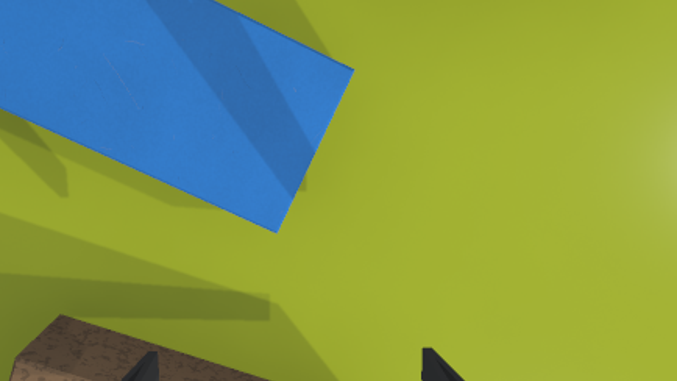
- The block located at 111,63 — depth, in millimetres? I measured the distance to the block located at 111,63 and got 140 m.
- 140 m can't be right. It looks like about 137 millimetres.
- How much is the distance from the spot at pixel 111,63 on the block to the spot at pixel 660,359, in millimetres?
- ~188 millimetres
